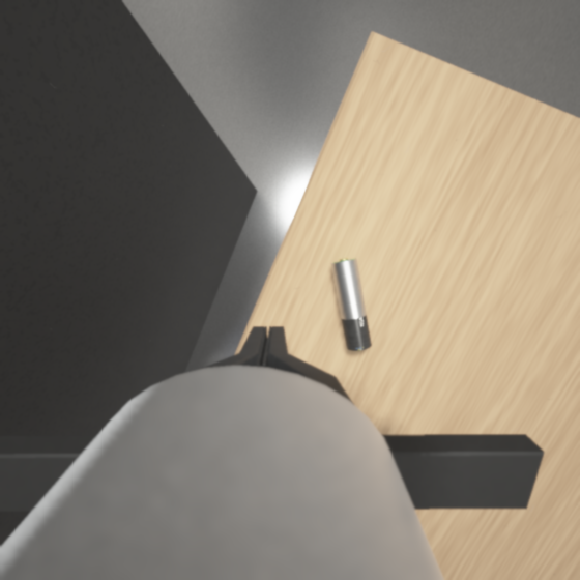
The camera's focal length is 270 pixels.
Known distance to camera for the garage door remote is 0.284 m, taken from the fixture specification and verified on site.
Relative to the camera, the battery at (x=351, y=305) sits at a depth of 0.145 m.
